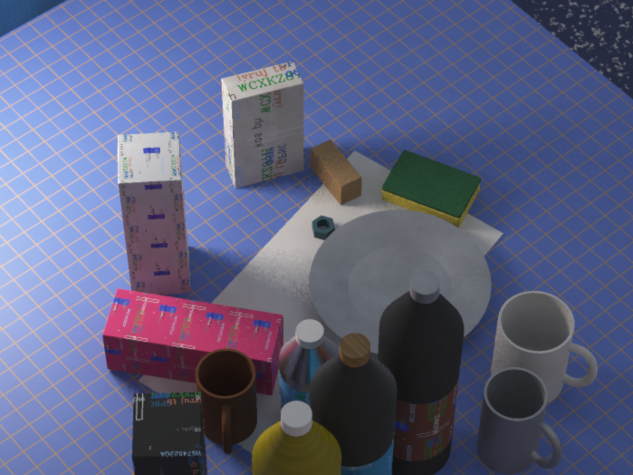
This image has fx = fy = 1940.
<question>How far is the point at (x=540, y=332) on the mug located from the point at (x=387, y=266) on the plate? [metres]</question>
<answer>0.21 meters</answer>
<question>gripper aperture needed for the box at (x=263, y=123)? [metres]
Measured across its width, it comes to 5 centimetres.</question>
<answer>0.05 meters</answer>
